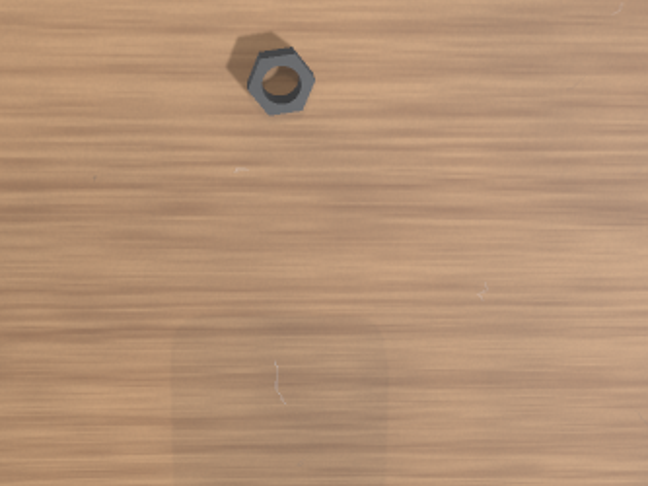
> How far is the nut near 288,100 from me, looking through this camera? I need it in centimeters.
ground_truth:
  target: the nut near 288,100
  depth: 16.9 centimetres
It's 16.9 centimetres.
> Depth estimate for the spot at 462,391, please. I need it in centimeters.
The depth is 20.3 centimetres.
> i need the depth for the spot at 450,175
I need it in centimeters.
The camera is 18.3 centimetres from the spot at 450,175.
